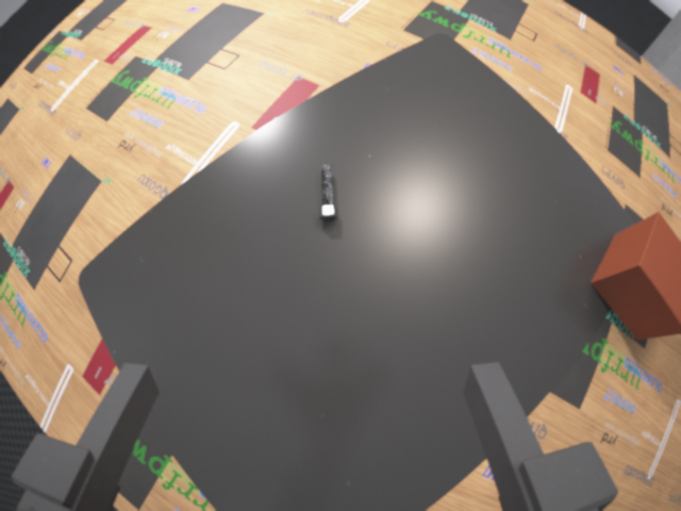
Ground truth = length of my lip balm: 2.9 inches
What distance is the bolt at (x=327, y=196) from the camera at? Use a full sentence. Seen from the camera, the bolt at (x=327, y=196) lies at a depth of 9.6 inches.
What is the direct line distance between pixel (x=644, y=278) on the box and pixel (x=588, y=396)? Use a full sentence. In the real scene, pixel (x=644, y=278) on the box and pixel (x=588, y=396) are separated by 4.1 inches, point to point.
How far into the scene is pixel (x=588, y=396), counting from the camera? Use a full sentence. Pixel (x=588, y=396) sits 8.3 inches from the camera.
